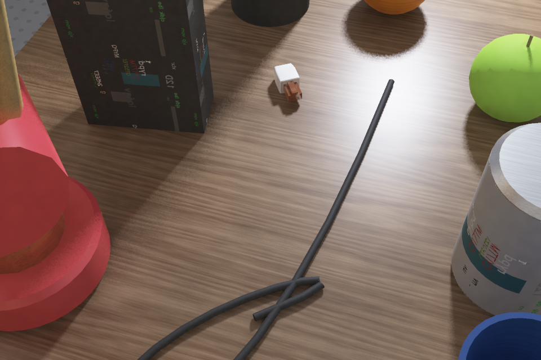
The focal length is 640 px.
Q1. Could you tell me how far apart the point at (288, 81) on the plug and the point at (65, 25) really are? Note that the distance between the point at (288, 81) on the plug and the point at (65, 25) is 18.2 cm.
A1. 18.2 cm

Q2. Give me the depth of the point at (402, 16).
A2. about 60.4 cm

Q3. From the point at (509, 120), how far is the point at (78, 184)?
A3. about 32.5 cm

